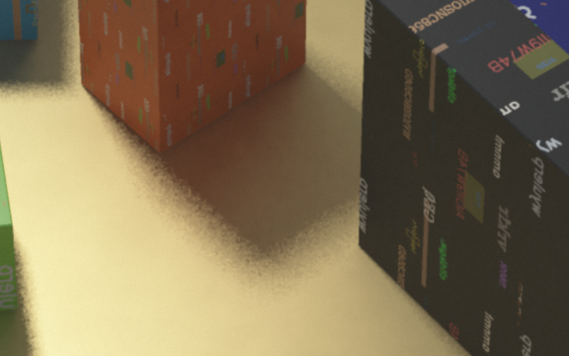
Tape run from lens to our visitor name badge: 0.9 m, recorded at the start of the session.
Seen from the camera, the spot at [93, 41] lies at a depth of 2.43 m.
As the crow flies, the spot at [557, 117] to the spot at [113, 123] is 0.33 m.
